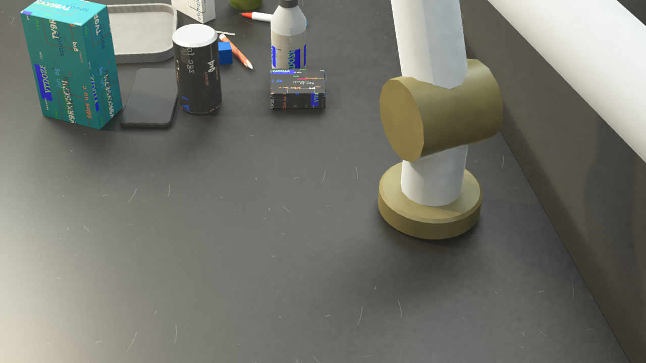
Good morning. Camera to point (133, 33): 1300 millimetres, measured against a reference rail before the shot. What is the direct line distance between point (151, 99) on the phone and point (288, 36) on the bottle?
200 millimetres.
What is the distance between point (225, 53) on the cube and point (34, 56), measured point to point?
268 millimetres.
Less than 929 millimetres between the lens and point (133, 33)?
No.
